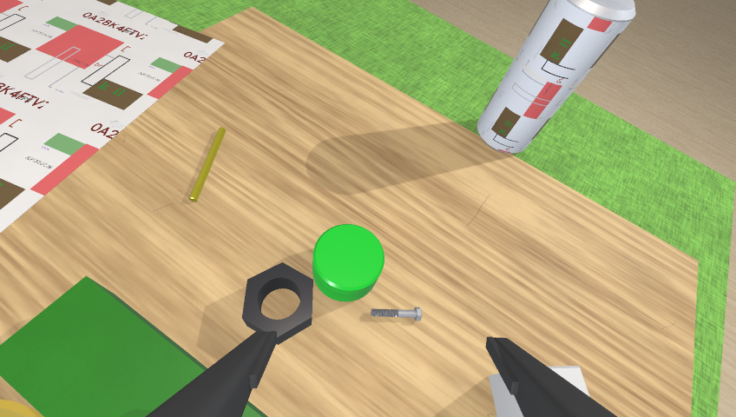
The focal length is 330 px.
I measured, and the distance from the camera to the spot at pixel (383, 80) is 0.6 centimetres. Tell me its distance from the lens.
Roughly 34.8 centimetres. The 0.6 centimetres figure must have the wrong number or unit.
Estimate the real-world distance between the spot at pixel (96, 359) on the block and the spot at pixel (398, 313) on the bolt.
That's roughly 15.8 centimetres.
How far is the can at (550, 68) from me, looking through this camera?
Around 24 centimetres.
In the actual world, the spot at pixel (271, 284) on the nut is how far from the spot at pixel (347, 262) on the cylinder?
Around 4.9 centimetres, point to point.
